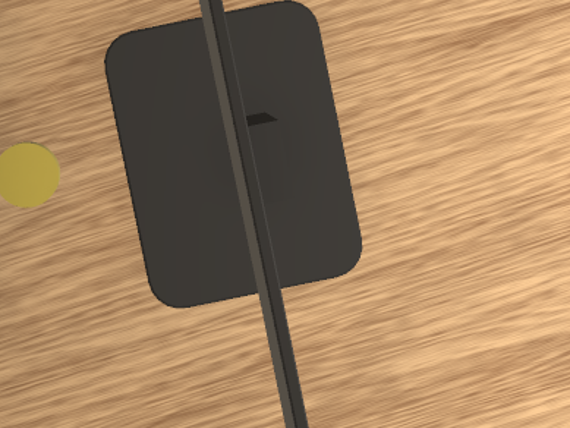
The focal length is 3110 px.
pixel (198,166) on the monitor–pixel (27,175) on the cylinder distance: 0.14 meters
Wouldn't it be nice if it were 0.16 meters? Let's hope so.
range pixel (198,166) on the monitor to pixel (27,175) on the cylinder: 0.14 meters
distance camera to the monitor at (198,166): 2.42 meters
